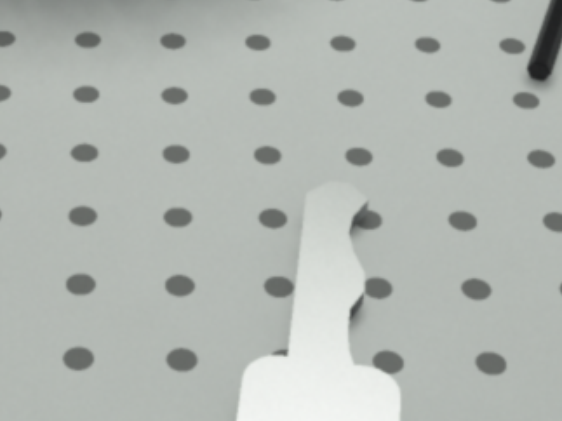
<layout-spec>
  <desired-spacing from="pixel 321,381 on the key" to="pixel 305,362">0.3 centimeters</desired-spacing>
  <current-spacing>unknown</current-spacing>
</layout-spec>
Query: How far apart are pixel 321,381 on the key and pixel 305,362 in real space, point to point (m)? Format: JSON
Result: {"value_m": 0.004}
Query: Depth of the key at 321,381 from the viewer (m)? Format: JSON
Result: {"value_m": 0.229}
